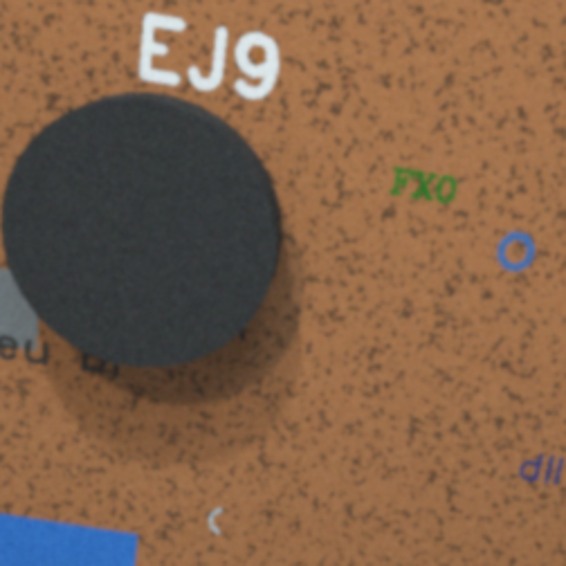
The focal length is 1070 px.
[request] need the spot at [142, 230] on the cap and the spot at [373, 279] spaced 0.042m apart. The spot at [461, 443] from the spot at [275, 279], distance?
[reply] Approx. 0.057m.
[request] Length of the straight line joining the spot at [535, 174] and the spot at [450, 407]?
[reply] Approx. 0.056m.
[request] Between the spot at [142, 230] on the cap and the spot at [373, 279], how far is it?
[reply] Approx. 0.05m.
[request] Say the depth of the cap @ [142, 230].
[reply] Approx. 0.227m.
